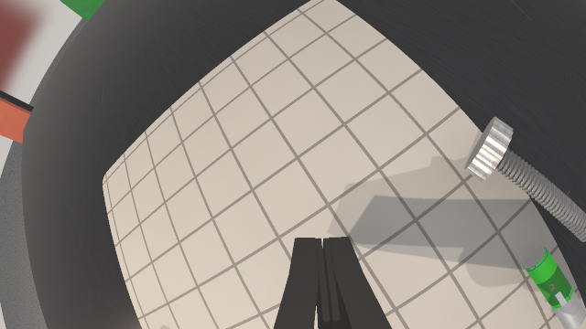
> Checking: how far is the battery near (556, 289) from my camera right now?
around 6.9 cm
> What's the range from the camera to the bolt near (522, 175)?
around 8.7 cm
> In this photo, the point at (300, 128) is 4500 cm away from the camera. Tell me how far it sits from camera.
It looks closer to 14.9 cm, so I'd double-check that 4500 cm.
